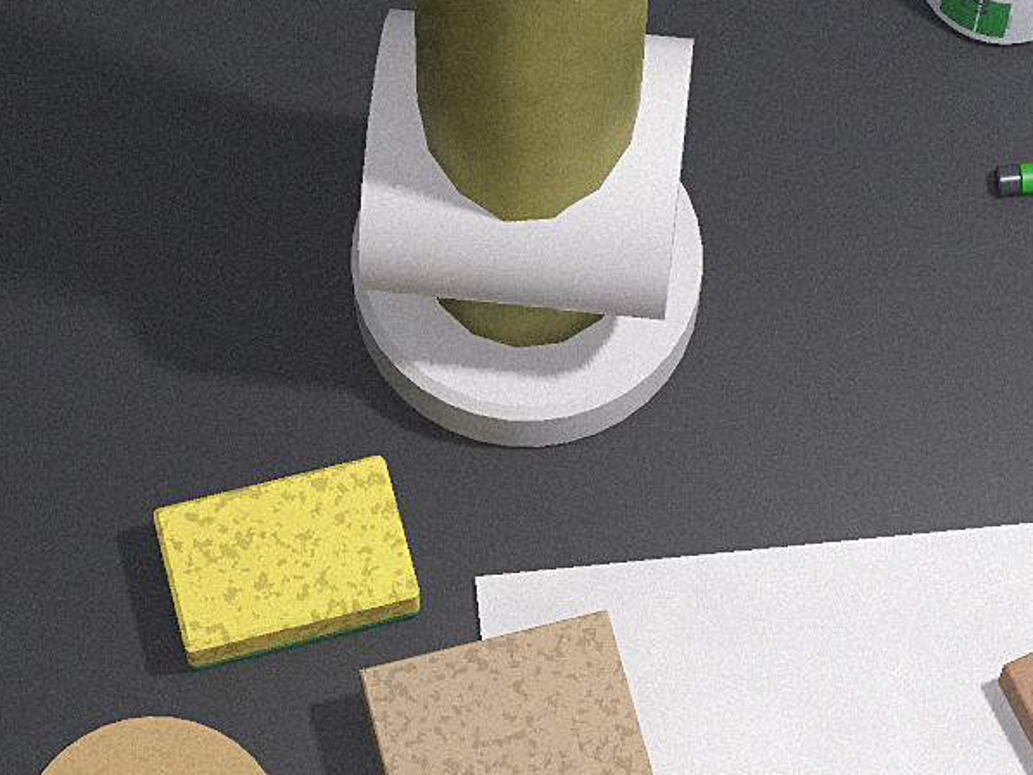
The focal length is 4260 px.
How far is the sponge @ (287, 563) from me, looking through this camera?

About 1.52 m.

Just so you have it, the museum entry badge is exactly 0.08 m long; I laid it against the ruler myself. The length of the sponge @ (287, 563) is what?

It's 0.08 m long.

